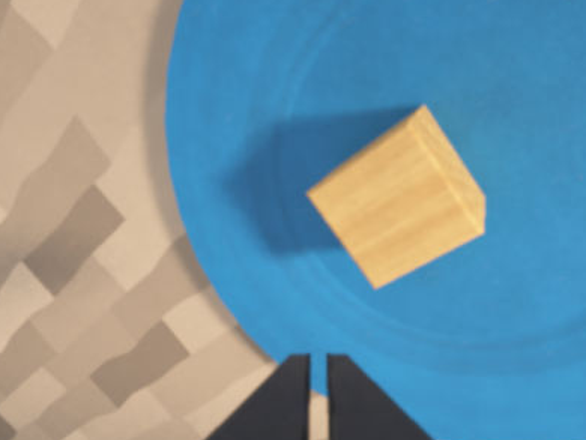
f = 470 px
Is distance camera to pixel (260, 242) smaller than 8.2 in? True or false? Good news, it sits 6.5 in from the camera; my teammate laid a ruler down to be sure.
true
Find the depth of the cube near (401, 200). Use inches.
about 4.5 in
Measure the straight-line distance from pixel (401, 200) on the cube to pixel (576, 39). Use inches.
about 2.3 in
